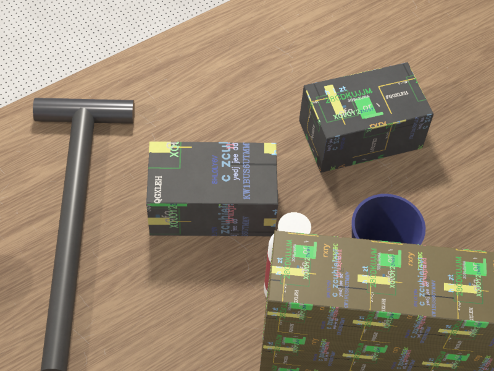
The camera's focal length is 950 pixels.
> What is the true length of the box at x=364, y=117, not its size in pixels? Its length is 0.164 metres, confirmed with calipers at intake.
0.164 metres, as you mentioned.
